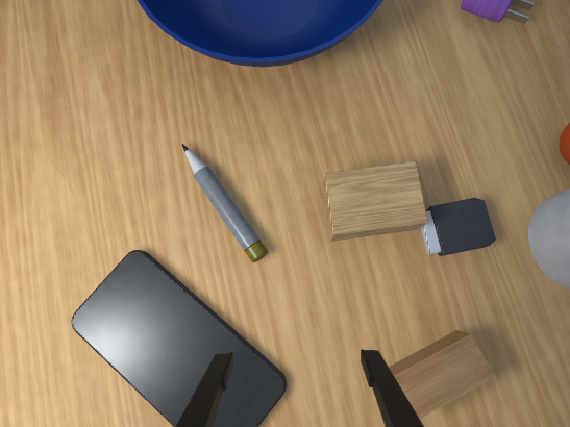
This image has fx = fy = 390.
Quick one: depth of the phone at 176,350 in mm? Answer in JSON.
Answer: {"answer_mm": 265}
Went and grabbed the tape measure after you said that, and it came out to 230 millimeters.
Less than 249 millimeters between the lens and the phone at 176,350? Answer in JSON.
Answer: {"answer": true}
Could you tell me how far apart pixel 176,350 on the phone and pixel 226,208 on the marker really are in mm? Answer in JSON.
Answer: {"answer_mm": 87}
